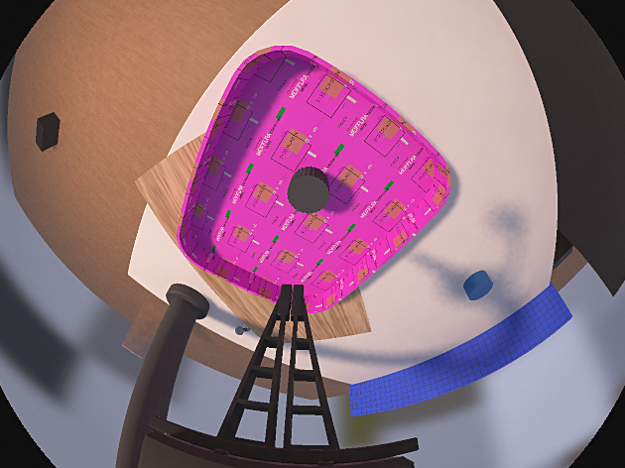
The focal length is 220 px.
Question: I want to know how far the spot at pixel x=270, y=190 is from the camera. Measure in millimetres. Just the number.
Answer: 222

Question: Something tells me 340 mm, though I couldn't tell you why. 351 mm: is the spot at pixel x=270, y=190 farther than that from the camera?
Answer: No.

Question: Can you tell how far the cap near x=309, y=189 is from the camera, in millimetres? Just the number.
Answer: 192

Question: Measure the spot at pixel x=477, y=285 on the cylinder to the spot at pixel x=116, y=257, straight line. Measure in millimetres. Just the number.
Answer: 2899

